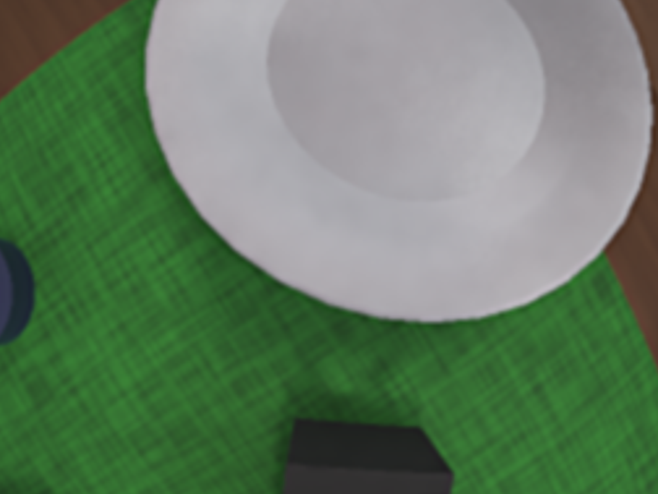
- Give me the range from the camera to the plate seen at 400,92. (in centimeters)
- Approx. 19.5 centimeters.
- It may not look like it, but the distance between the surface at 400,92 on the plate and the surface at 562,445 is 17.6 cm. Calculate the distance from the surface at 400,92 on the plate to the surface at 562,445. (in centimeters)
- 17.6 centimeters.
